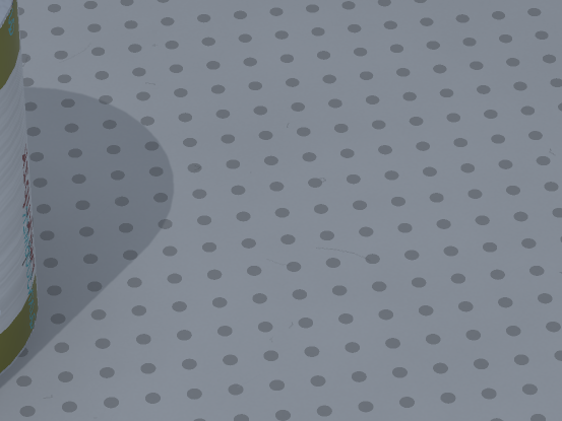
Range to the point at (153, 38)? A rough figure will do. 0.86 m
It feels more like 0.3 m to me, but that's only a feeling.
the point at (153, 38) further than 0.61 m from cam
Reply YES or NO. YES
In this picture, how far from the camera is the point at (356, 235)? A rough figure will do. 0.8 m
